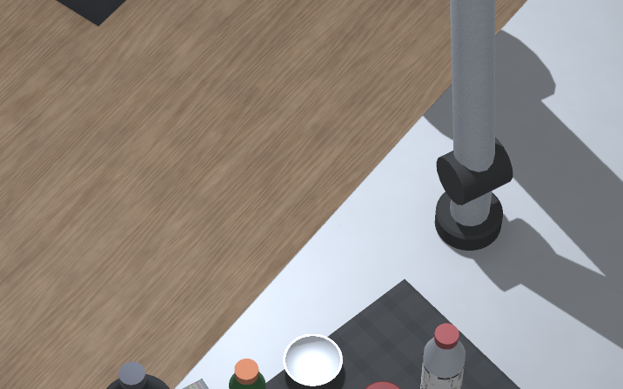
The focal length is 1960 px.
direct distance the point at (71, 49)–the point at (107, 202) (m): 0.36
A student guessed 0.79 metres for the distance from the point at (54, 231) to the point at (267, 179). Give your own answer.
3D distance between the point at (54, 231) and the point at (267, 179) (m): 0.39
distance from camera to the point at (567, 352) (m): 2.58
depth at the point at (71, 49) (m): 3.73
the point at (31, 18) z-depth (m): 3.77
